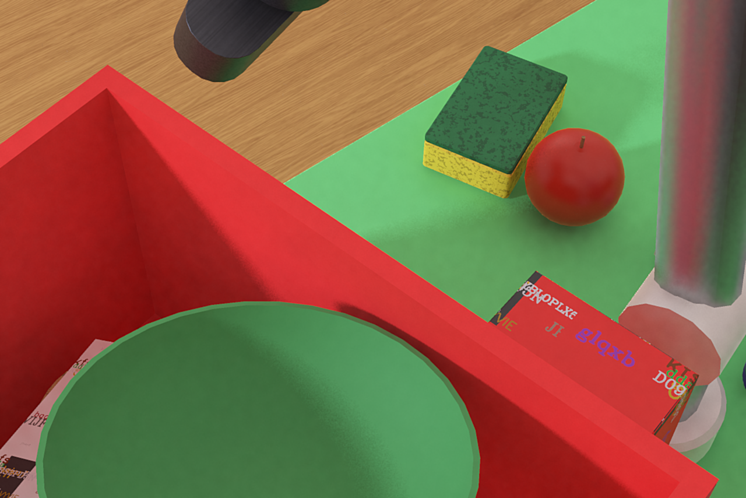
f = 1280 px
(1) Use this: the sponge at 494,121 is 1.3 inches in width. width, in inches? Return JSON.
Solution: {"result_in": 1.3}
